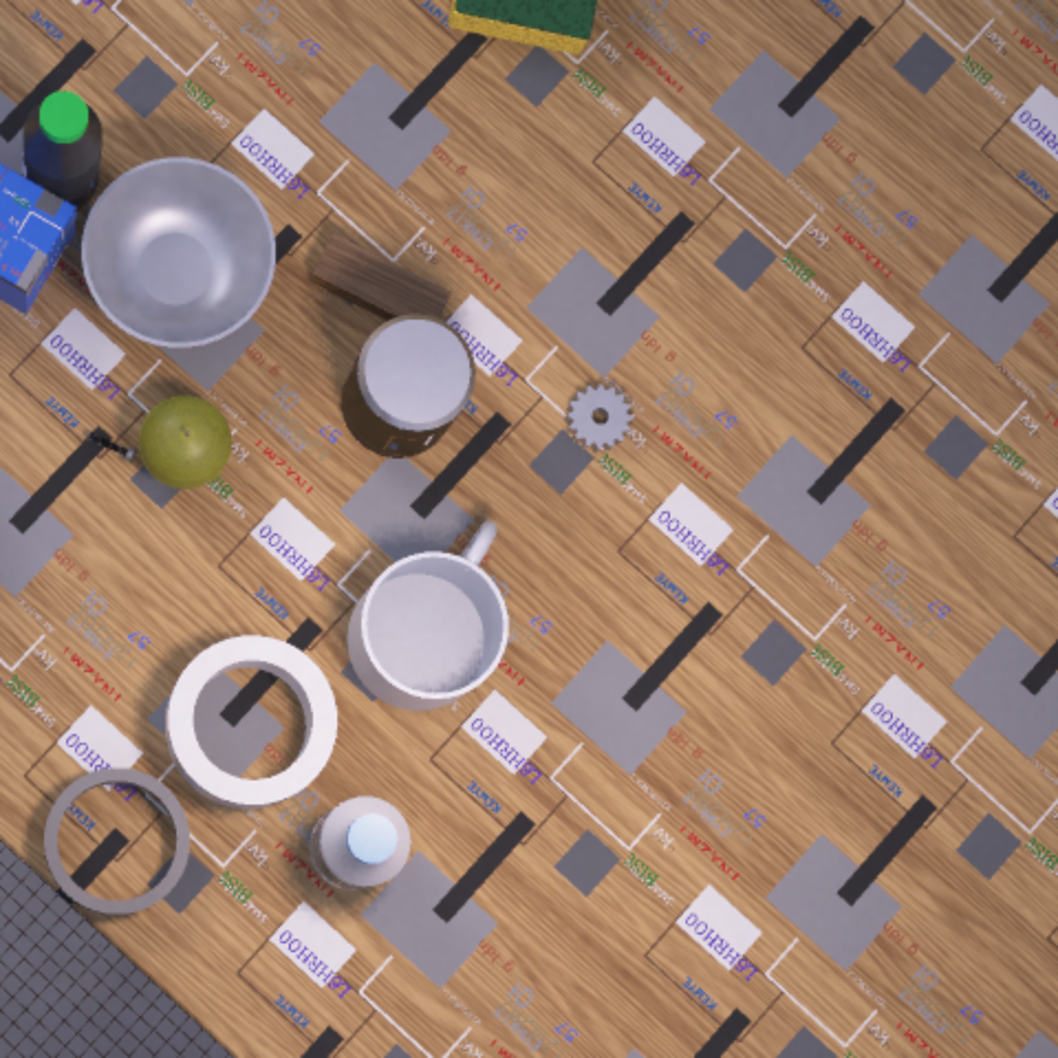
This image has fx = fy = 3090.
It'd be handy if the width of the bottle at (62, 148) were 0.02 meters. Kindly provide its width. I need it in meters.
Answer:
0.05 meters
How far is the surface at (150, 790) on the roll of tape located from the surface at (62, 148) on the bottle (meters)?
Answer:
0.41 meters
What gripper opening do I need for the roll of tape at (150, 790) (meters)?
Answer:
0.09 meters
